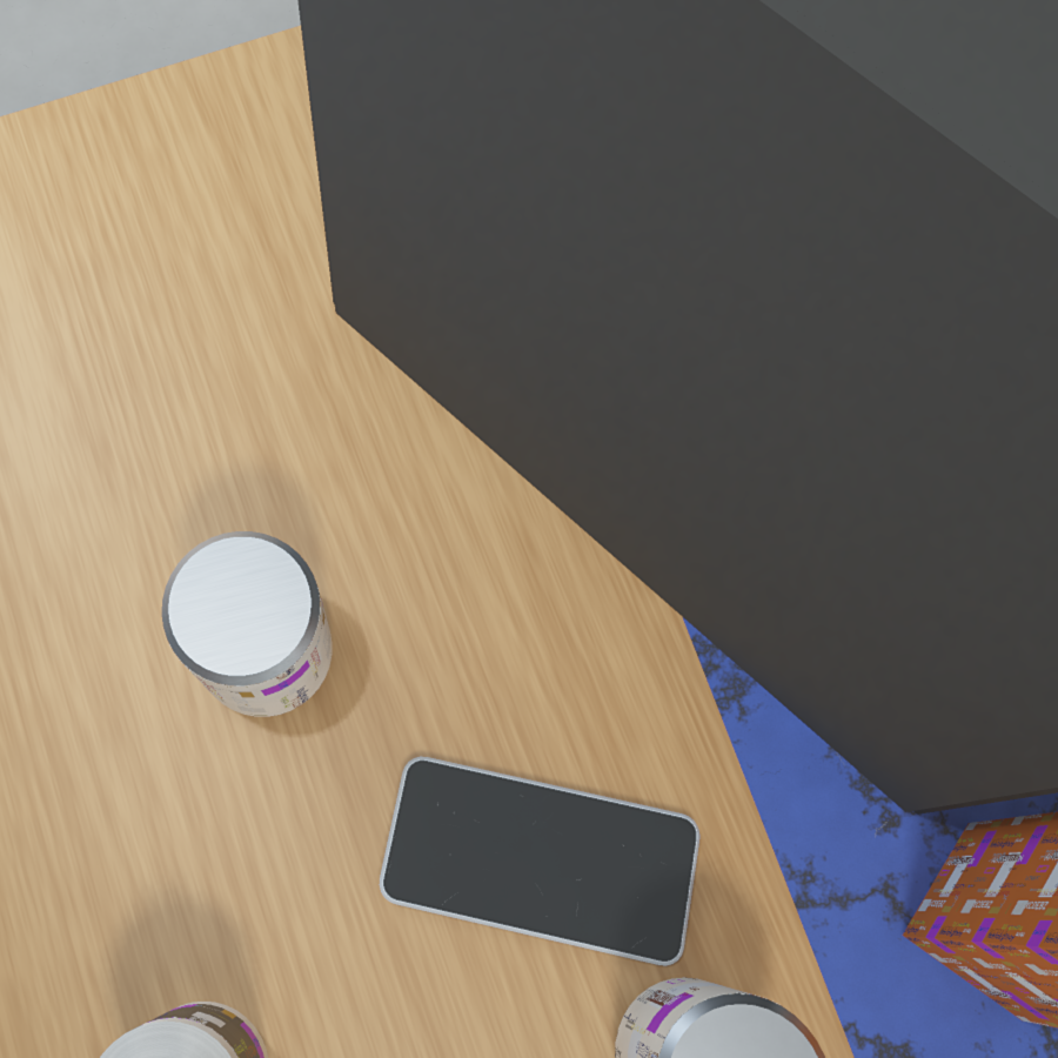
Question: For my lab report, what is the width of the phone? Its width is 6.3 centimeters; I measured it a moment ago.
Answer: 6.3 centimeters

